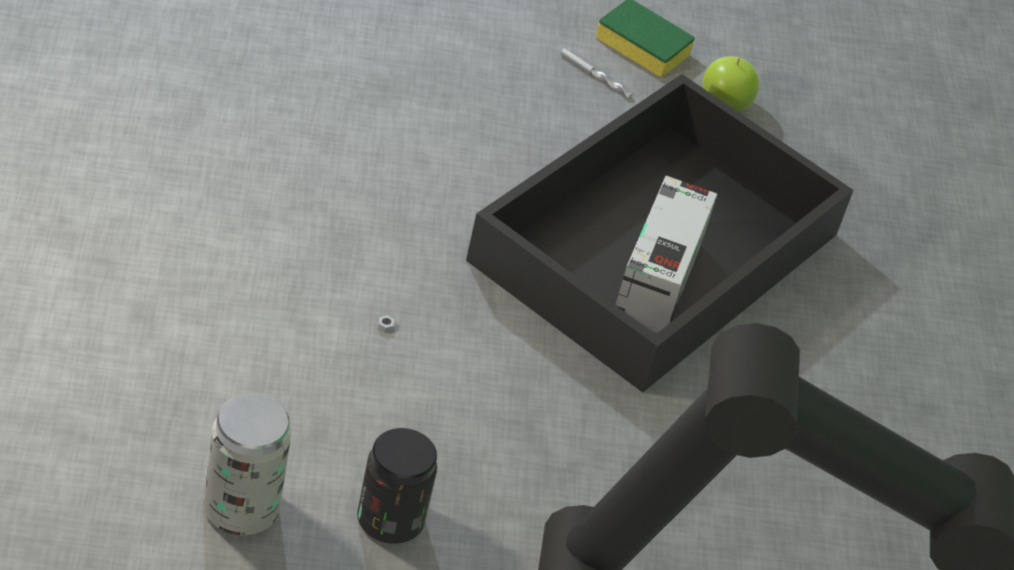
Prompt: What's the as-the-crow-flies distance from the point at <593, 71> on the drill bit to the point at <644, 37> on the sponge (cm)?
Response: 9

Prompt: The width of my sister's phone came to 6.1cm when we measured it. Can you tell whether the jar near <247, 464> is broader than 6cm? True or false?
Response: true

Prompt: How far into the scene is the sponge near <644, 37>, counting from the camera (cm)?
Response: 285

